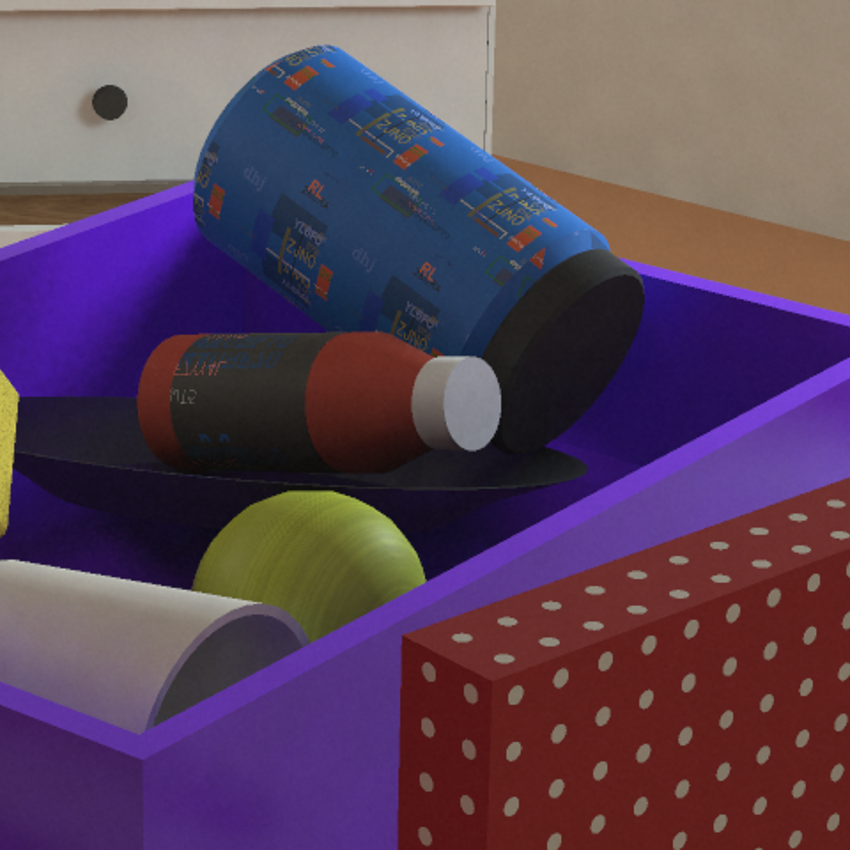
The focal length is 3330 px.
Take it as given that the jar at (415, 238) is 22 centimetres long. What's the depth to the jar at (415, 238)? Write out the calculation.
Real span = 22.0 cm (given)
Endpoints: (224, 111), (607, 383)
Span in the image = √((607 - 224)² + (383 - 111)²) = 470 px
Distance = focal length × real span / span in the image = 3330 × 22.0 / 470 = 155.9 cm
